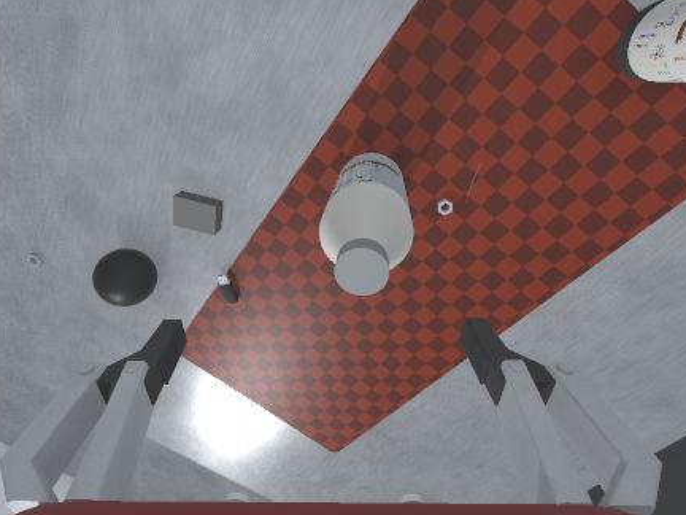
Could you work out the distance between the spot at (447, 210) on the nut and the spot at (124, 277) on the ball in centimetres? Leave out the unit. 33.9
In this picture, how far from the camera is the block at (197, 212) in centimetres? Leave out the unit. 36.3
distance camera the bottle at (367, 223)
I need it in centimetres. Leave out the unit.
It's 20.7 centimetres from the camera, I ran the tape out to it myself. 20.7
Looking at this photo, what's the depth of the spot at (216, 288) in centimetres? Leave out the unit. 40.9
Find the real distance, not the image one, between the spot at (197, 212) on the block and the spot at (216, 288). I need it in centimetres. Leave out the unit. 10.2
